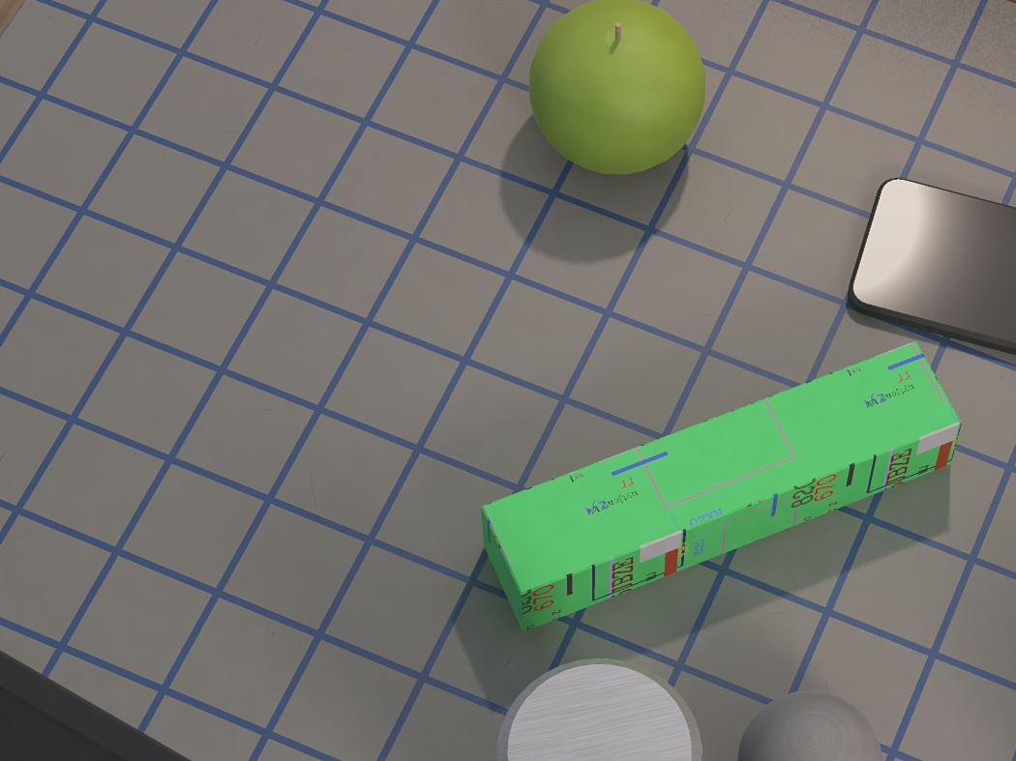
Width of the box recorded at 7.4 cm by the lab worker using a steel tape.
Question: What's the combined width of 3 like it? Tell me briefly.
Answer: It works out to 22.2 cm.

